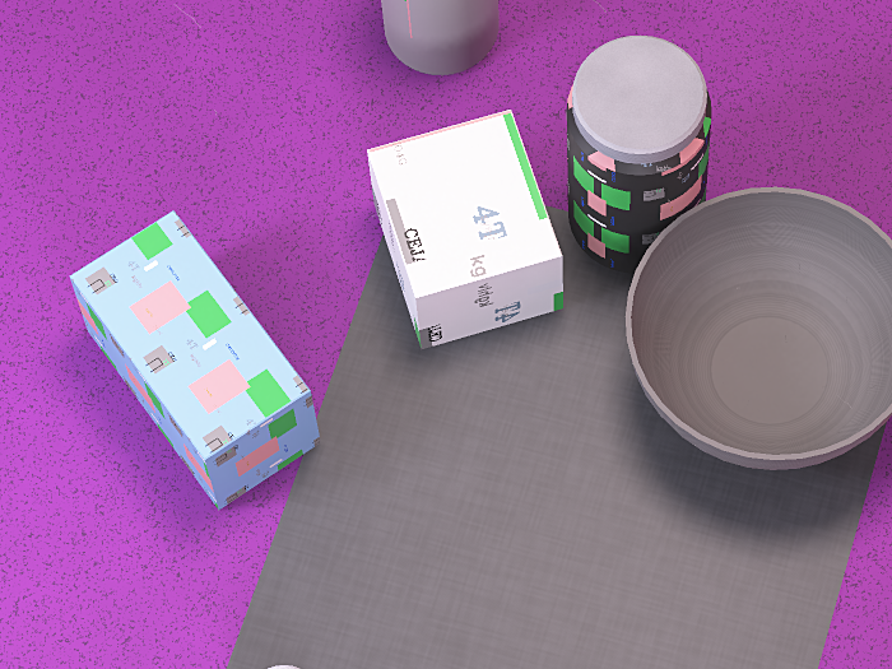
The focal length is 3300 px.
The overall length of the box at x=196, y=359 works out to 15 centimetres.
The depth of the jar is 171 centimetres.
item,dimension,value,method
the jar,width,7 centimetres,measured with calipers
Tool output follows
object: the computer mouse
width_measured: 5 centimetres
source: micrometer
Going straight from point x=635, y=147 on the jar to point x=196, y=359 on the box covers 24 centimetres.
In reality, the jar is 7 centimetres wide.
